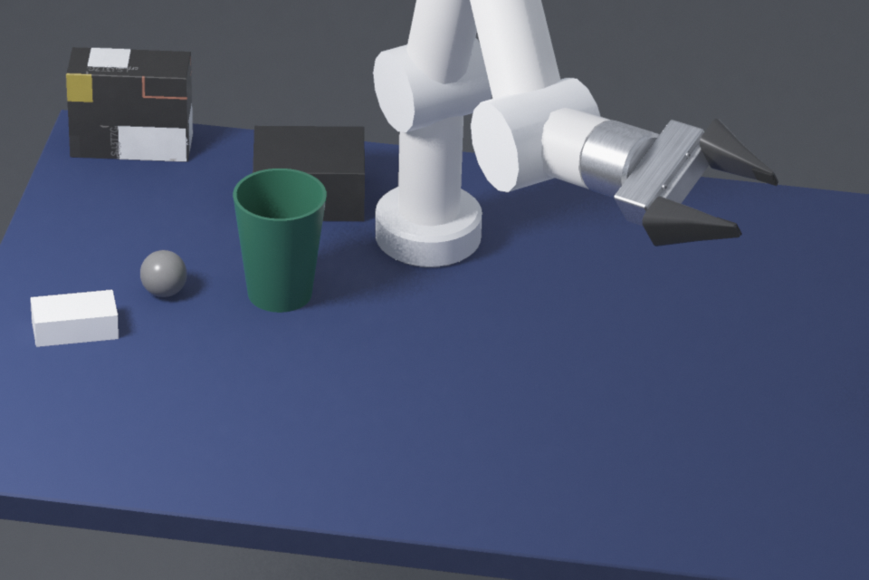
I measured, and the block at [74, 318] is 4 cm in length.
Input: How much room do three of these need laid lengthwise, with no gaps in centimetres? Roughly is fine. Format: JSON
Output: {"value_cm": 12}
